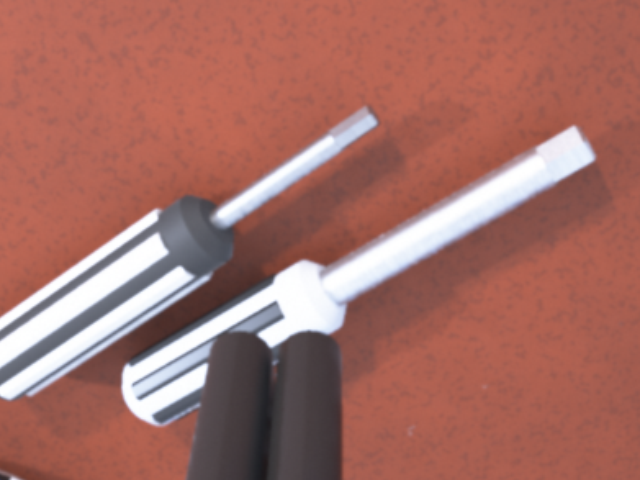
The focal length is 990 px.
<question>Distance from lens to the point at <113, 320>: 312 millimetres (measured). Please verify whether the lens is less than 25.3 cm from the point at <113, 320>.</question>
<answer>nope</answer>
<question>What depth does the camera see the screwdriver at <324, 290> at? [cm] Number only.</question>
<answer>31.2</answer>
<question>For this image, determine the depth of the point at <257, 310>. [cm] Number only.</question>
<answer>31.4</answer>
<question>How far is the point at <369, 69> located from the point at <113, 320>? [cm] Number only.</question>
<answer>11.1</answer>
